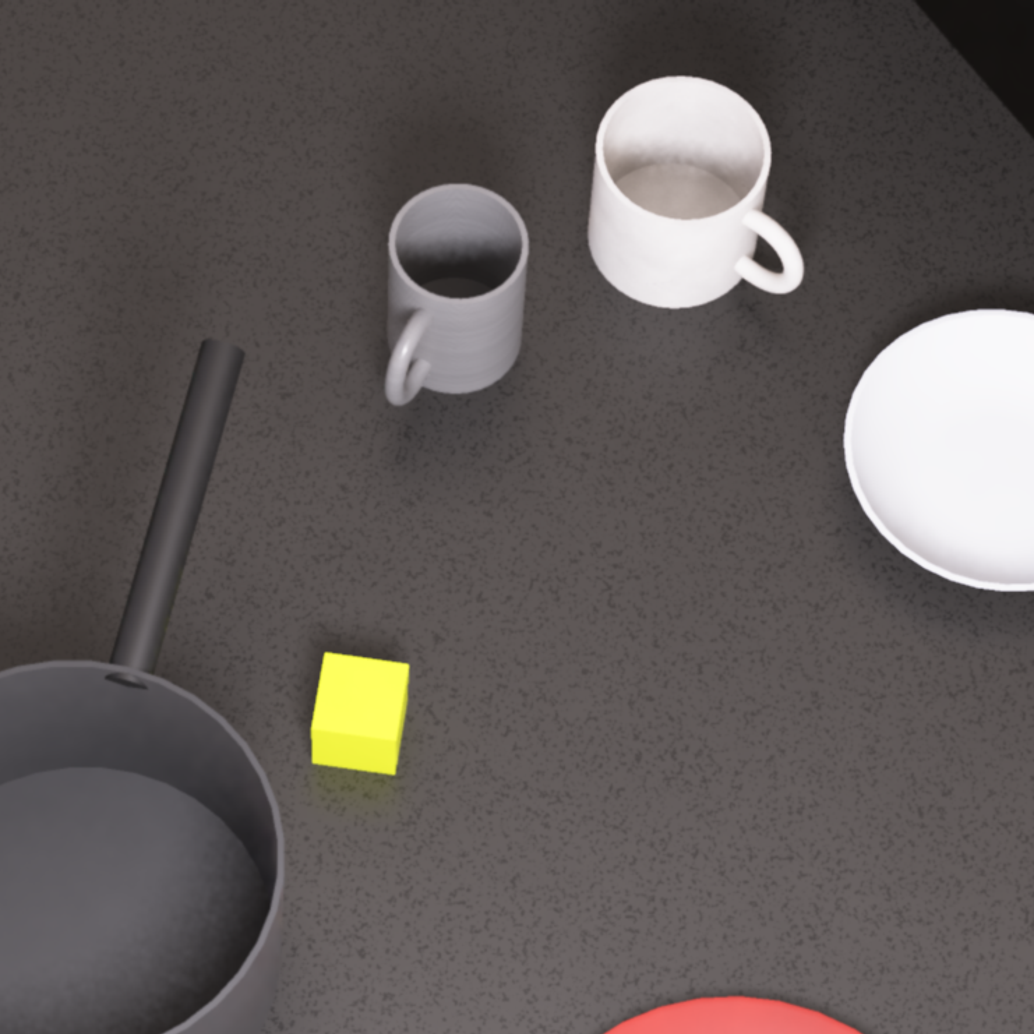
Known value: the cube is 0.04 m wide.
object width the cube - 0.04 m
